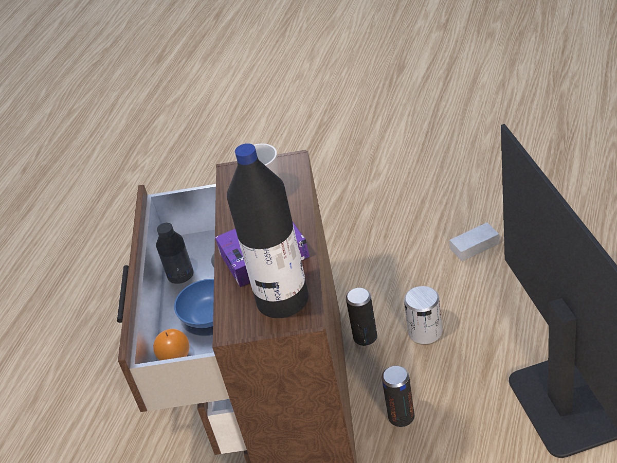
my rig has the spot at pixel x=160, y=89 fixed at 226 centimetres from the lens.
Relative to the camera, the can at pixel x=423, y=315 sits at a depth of 151 centimetres.
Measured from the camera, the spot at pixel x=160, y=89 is 226 centimetres away.
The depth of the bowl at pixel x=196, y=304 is 137 centimetres.
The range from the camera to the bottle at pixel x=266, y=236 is 109 centimetres.
